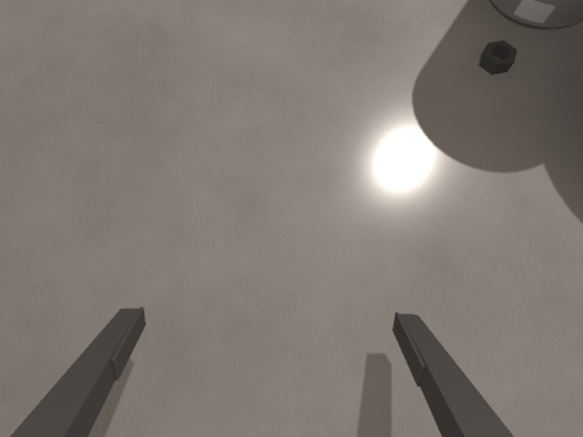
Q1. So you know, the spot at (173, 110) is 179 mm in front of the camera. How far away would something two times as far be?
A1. 358 mm

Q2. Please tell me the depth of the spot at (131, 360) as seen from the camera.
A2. 141 mm

